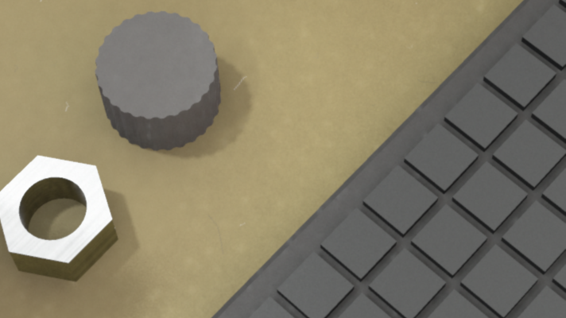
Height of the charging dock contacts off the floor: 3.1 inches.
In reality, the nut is 1.3 inches wide.
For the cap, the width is 1.5 inches.
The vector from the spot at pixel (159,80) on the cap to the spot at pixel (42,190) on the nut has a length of 2 inches.
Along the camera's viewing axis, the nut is 18.4 inches out.
